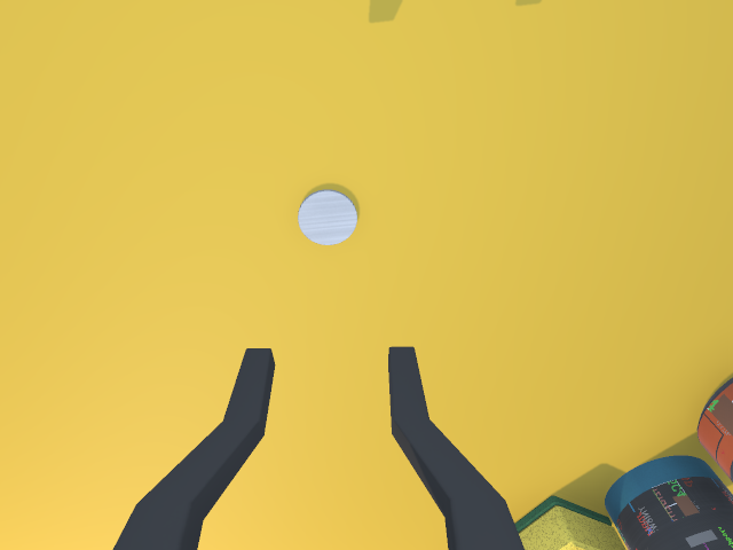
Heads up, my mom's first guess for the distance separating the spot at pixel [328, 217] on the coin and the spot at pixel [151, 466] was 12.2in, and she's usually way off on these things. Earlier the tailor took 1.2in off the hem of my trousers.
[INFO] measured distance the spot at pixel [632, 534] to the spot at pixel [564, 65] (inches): 10.7
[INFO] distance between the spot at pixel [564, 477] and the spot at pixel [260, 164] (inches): 10.3
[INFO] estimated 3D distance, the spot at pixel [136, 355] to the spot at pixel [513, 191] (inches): 7.2
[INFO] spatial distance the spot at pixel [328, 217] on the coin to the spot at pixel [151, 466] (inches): 7.1
